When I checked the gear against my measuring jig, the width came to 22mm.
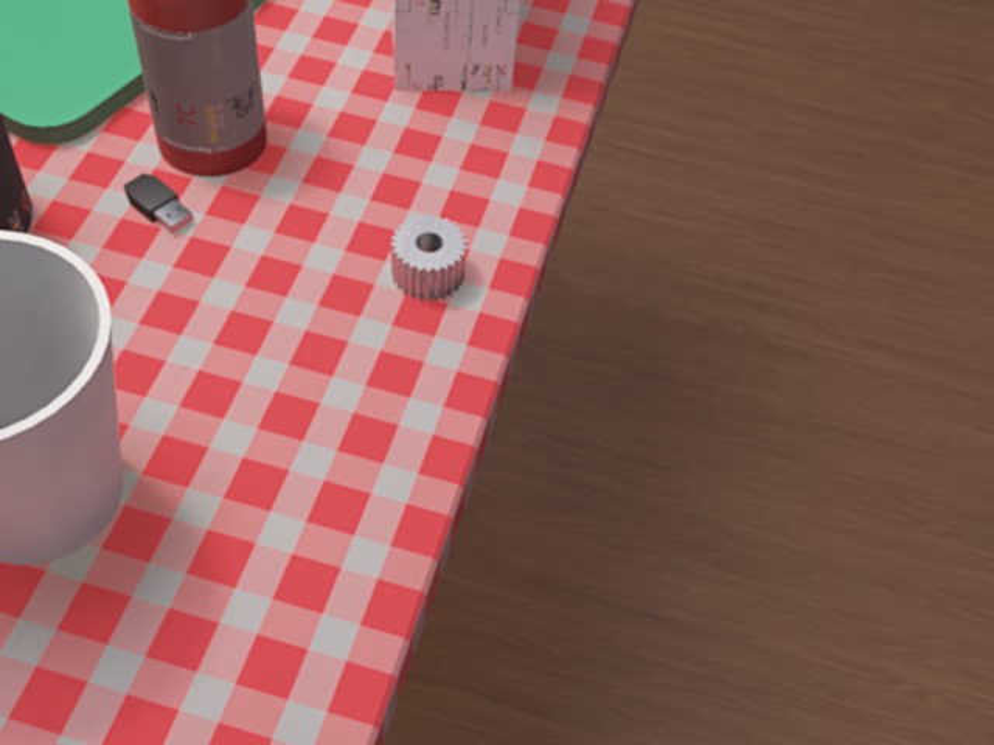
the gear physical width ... 22mm.
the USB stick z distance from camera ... 379mm.
